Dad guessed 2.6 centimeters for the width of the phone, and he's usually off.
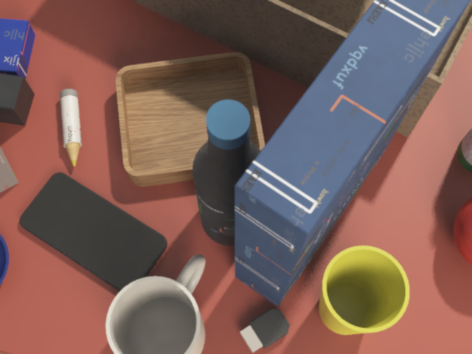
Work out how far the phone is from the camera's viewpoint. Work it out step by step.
Real size ≈ 6.8 cm
Edges: (74, 261), (112, 203)
Apparent size = √((112 - 74)² + (261 - 203)²) = 69 px
Focal length ≈ 640 px
Distance from the camera = focal length · real size / apparent size = 640 · 6.8 / 69 = 63.1 cm
